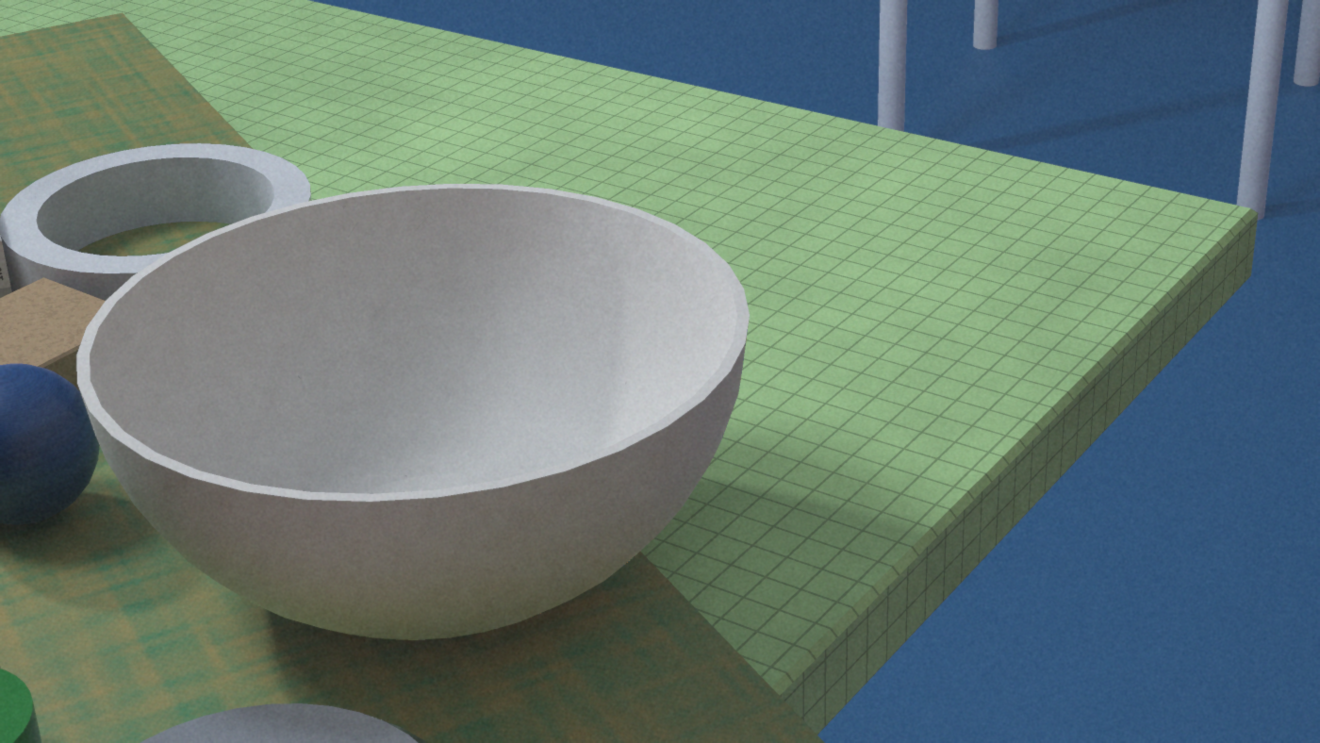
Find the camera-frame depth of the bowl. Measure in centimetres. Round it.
The bowl sits about 61 centimeters away.

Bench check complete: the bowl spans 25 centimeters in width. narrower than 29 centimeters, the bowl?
yes

